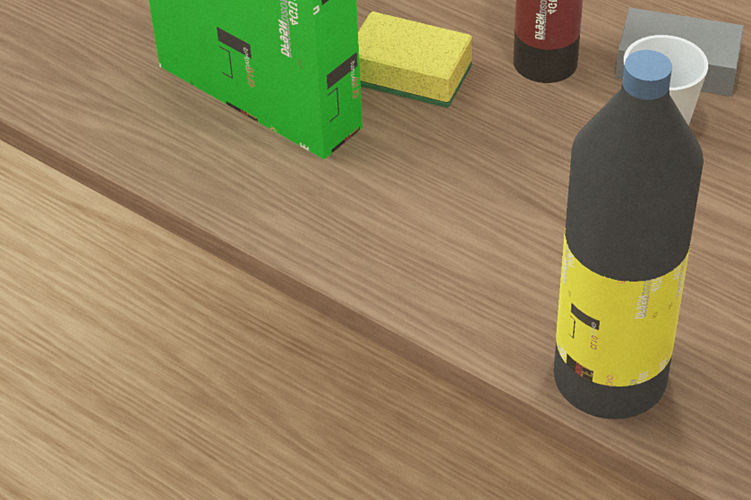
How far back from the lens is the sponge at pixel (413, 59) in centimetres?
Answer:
It's roughly 143.6 cm from the lens.
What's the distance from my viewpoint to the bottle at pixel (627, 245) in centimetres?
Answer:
Around 107.4 cm.
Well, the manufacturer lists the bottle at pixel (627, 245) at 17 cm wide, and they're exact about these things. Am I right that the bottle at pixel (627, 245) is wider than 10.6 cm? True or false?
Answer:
true
